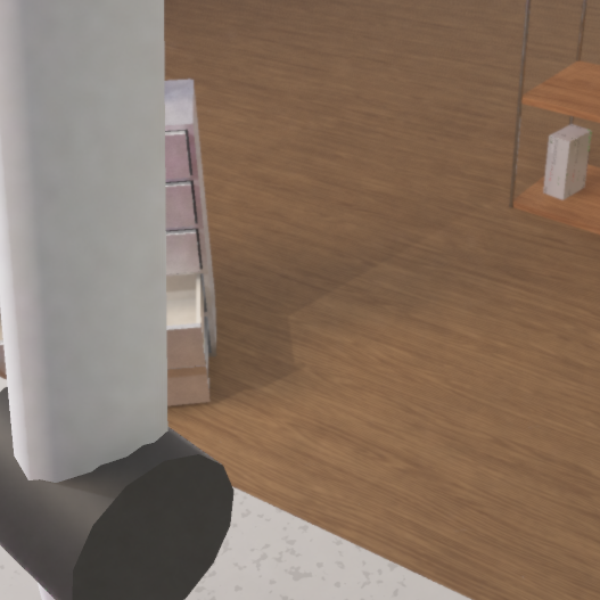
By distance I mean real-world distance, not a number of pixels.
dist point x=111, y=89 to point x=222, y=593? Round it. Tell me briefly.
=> approx 37 cm
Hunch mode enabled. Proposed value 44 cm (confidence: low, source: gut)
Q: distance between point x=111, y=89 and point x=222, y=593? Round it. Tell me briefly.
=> Straight line: 37 cm.
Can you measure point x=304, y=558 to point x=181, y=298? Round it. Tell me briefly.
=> approx 134 cm
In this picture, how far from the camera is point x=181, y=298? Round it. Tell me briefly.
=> That's 193 cm.
